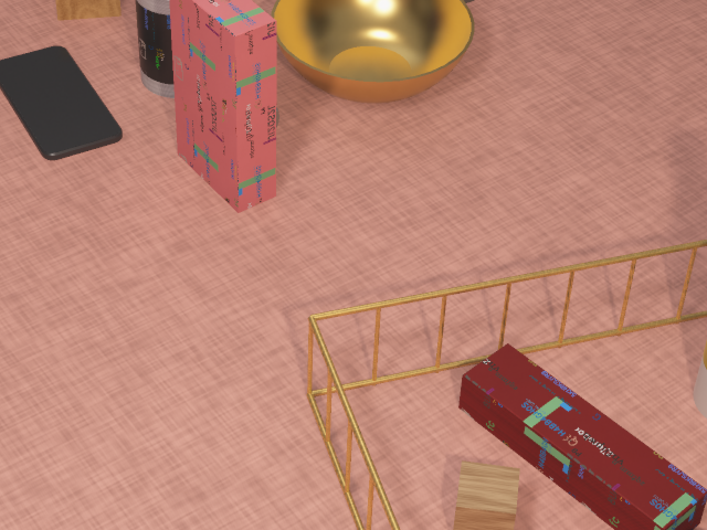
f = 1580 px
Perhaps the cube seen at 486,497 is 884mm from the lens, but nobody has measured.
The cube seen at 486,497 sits 1041mm from the camera.
